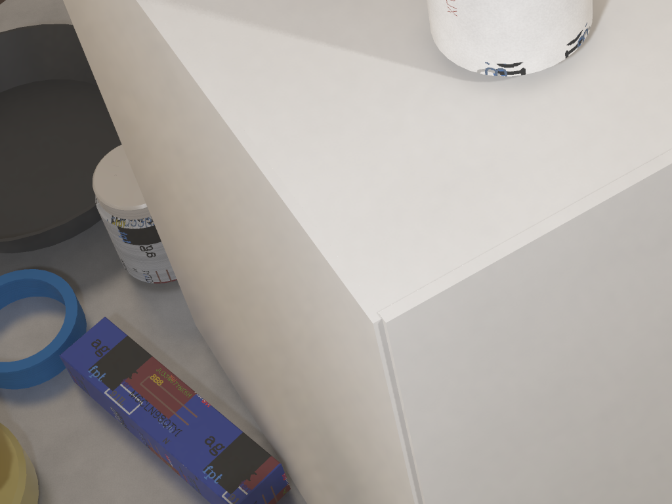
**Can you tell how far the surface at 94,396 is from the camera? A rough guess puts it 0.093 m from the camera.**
Depth: 1.037 m.

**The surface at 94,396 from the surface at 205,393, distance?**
Straight line: 0.081 m.

